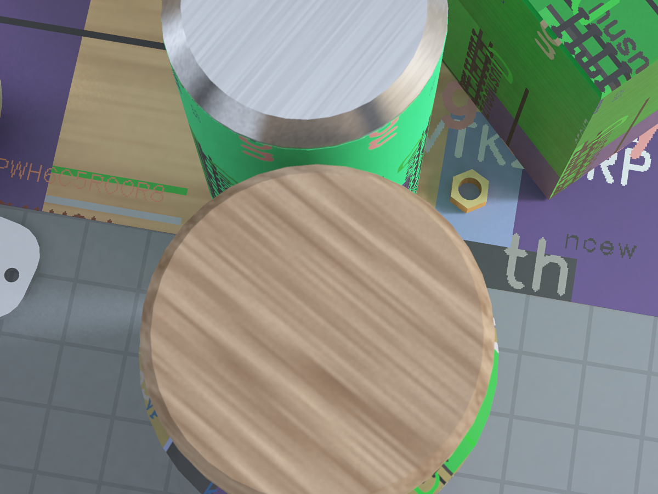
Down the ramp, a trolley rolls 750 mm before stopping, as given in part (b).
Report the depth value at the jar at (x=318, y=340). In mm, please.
The depth is 237 mm.
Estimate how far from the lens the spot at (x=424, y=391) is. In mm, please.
It's roughly 235 mm from the lens.
